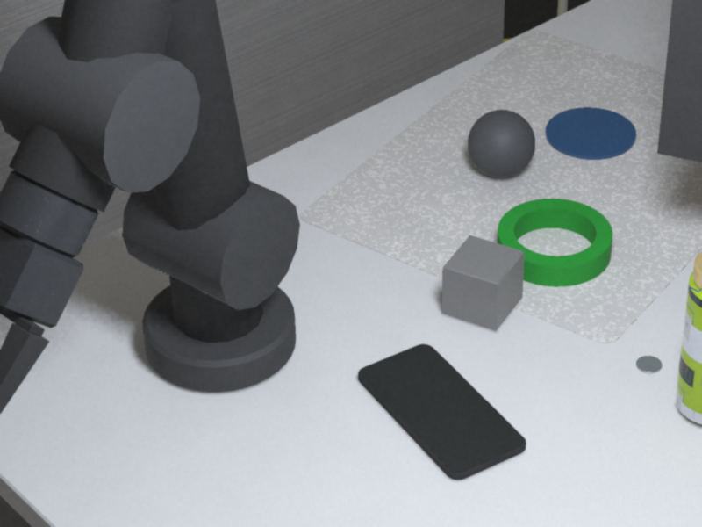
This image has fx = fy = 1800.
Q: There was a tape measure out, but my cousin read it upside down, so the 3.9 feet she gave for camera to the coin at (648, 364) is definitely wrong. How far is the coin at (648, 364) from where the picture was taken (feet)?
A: about 5.1 feet
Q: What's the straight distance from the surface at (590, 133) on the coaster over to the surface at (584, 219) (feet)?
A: about 0.6 feet
